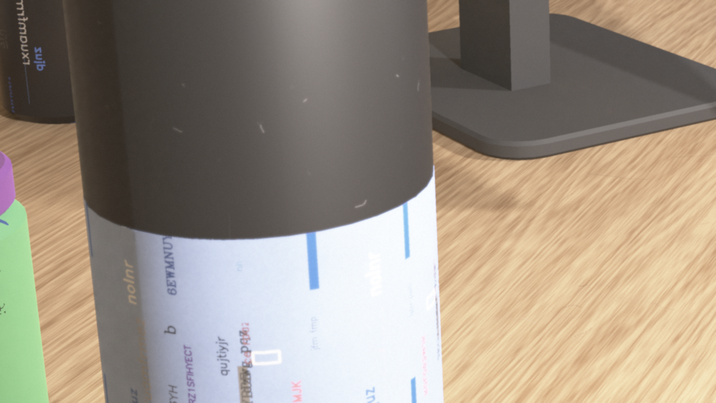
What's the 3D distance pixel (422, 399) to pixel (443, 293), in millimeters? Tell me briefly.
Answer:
I'd say 325 millimeters.
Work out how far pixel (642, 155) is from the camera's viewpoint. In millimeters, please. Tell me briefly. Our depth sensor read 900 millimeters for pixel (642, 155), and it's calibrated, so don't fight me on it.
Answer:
It's 900 millimeters, as stated.
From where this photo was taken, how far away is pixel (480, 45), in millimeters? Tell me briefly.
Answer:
996 millimeters.
